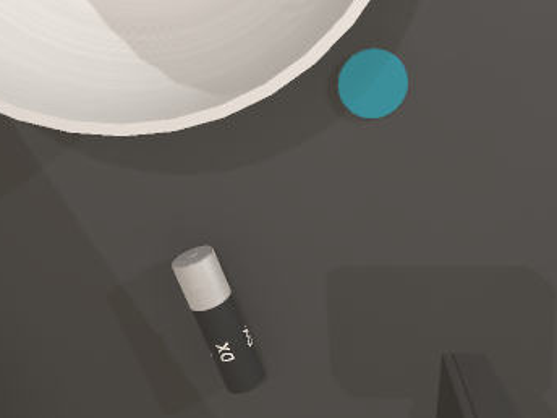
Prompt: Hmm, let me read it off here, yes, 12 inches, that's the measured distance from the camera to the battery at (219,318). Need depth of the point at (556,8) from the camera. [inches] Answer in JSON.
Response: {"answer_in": 10.8}

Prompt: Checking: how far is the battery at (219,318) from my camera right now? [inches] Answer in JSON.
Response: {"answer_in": 12}

